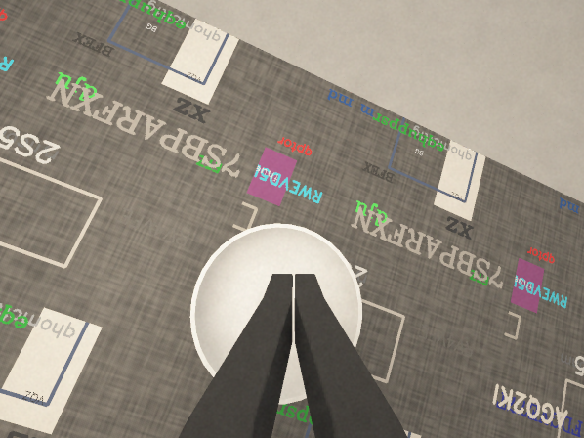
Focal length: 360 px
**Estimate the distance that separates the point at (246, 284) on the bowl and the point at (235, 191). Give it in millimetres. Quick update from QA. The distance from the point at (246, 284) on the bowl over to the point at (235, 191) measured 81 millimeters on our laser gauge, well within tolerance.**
81 millimeters

